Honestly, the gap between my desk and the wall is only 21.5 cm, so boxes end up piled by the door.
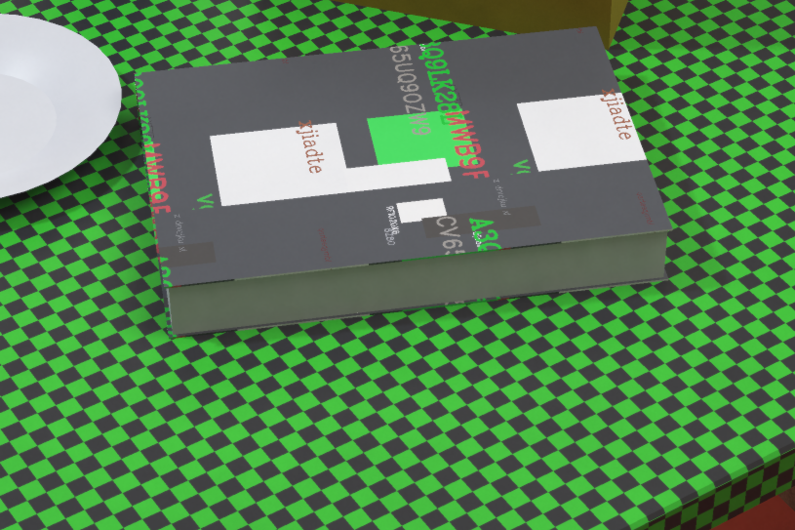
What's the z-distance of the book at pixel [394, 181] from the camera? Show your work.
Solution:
Physical span ~ 23.7 cm
Edge pixels: (150, 206), (641, 148)
Span in the image = sqrt((641 - 150)**2 + (206 - 148)**2) = 494 px
Focal length ~ 2510 px
Depth = focal length * physical span / span in the image = 2510 * 23.7 / 494 = 120.4 cm
